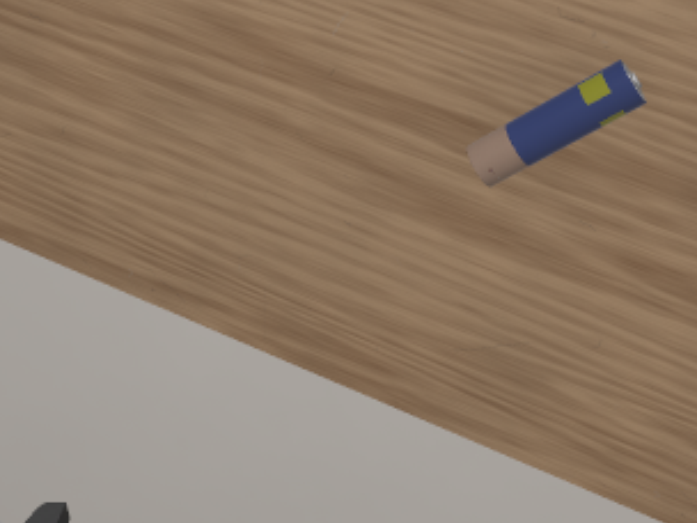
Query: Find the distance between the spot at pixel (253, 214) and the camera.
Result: 381 millimetres.
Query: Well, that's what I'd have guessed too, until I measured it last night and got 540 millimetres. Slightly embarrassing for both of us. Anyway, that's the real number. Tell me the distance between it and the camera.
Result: 540 millimetres.
